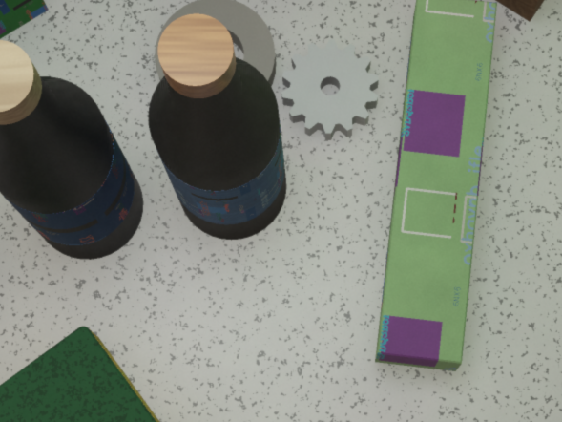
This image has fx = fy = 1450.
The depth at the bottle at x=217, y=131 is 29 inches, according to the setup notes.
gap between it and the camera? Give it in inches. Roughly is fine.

29

